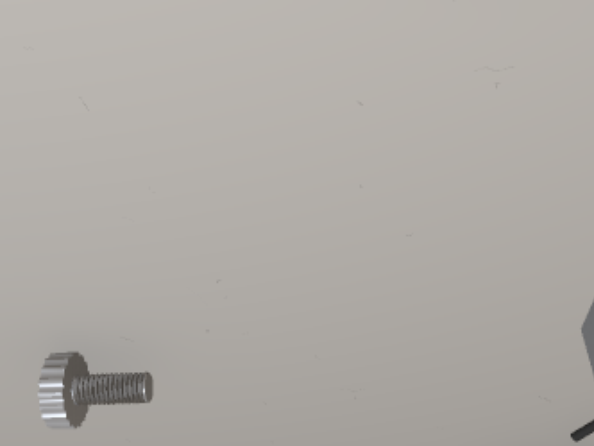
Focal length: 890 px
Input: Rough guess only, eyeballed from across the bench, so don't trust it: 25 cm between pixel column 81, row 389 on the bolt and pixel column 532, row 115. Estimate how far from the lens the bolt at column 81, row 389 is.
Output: 33.7 cm, roughly.
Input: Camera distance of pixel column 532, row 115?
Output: Close to 24.9 cm.
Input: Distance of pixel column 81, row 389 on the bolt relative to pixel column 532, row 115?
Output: My estimate is 19.4 cm.
